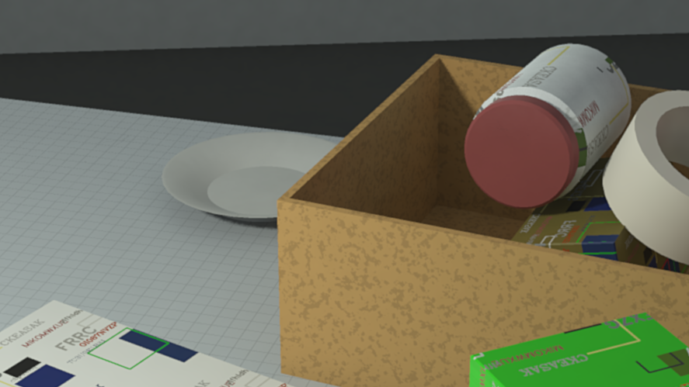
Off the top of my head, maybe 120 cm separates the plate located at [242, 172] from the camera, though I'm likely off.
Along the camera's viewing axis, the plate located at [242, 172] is 132.7 cm out.
